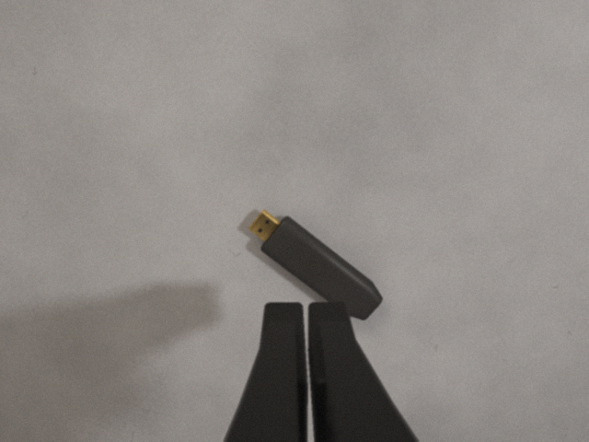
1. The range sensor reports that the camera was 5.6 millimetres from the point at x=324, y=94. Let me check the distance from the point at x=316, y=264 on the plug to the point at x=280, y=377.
About 69 millimetres
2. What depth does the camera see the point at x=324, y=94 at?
I think there's been a mix-up: it looks like 129 millimetres, not 5.6 millimetres.
